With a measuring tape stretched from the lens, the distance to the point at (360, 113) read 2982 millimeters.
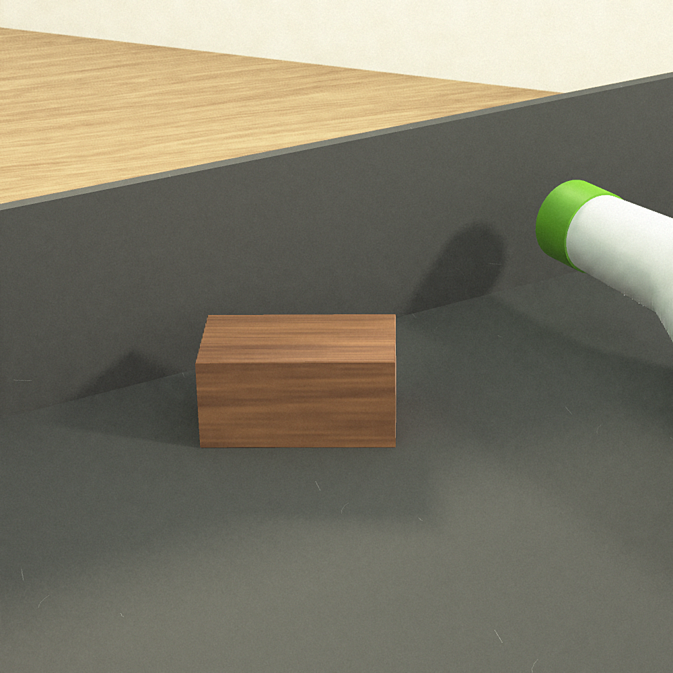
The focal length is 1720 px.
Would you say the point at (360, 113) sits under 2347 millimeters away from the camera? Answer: Nope.
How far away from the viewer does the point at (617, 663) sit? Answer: ~403 millimeters.
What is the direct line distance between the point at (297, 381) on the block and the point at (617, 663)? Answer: ~136 millimeters.
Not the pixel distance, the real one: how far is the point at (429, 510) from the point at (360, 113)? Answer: ~2550 millimeters.
